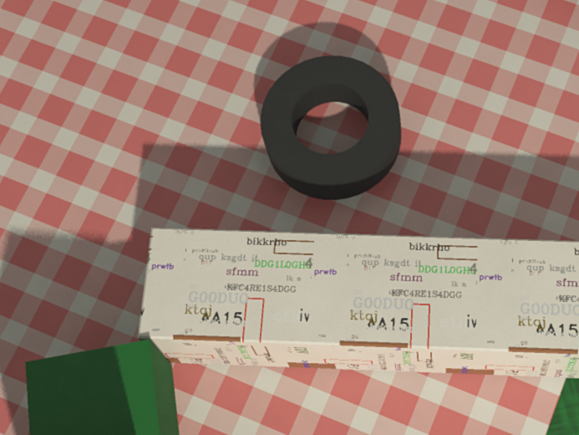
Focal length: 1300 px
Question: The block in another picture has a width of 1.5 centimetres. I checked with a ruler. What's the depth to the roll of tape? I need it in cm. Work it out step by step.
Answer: Physical size ≈ 5.7 cm
Opposite edges: (267, 149), (398, 105)
Size in pixels = √((398 − 267)² + (149 − 105)²) = 138 px
Depth = focal length × physical size / size in pixels = 1300 × 5.7 / 138 = 53.7 cm
